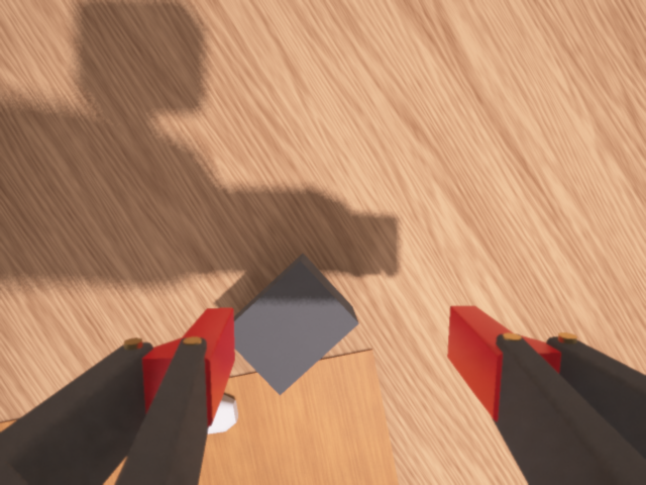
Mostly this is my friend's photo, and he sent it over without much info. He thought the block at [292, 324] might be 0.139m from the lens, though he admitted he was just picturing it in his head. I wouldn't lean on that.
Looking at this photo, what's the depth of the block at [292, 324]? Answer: Looks like 0.215m.
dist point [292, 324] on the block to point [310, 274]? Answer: Estimated: 0.025m.
